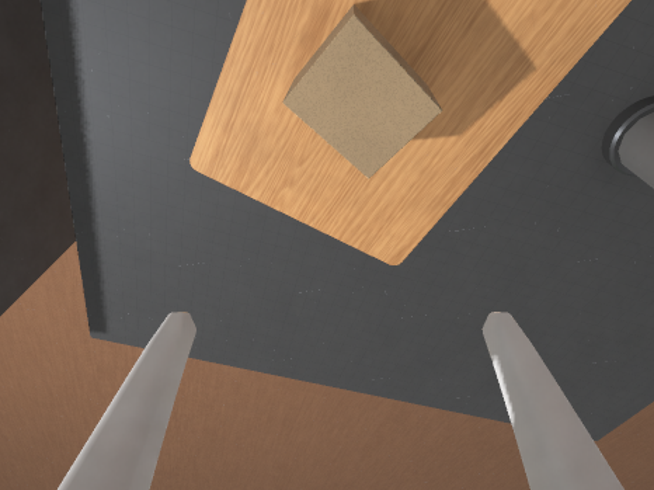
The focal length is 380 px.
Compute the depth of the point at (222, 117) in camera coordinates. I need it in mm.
464 mm

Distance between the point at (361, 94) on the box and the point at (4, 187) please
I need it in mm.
649 mm

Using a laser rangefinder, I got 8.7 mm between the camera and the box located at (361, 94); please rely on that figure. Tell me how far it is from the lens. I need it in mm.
It looks closer to 349 mm, so I'd double-check that 8.7 mm.

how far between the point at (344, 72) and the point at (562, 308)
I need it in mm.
525 mm

